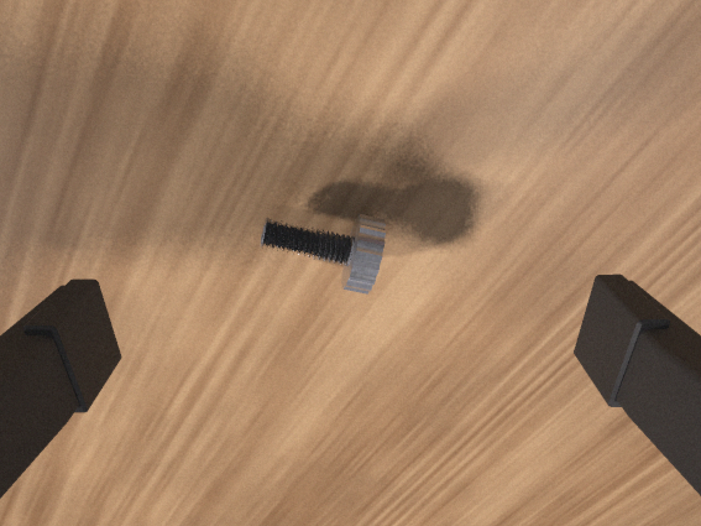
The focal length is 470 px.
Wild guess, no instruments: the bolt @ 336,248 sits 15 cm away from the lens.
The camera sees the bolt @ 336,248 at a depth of 11 cm.
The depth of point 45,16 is 10 cm.
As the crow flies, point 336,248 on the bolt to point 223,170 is 3 cm.
